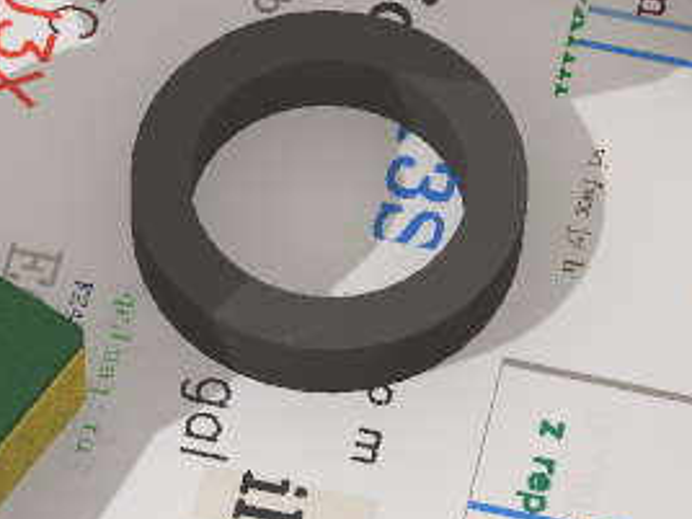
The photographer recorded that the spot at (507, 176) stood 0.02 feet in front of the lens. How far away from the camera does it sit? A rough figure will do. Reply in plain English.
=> That 0.02 feet doesn't fit this picture. I'd estimate 4 feet.
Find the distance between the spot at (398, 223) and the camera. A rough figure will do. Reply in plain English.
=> 4 feet, roughly.
